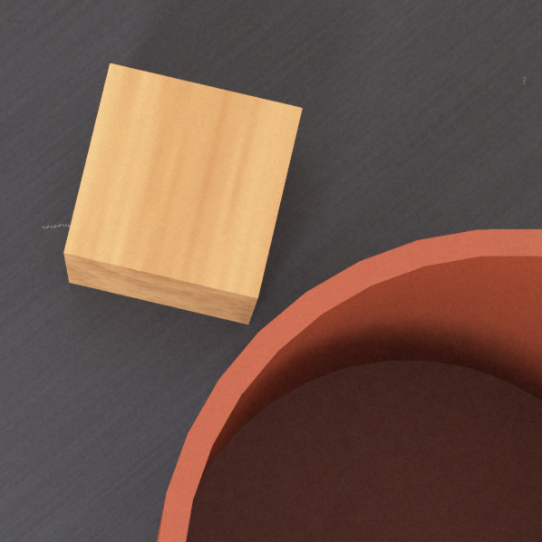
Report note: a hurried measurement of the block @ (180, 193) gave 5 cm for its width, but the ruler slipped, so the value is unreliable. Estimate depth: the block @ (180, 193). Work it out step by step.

Physical size ≈ 2.9 cm
Opposite edges: (83, 171), (277, 216)
Size in the image = √((277 − 83)² + (216 − 171)²) = 199 px
Focal length ≈ 2370 px
Distance from the camera = focal length × physical size ÷ size in the image = 2370 × 2.9 ÷ 199 = 34.5 cm
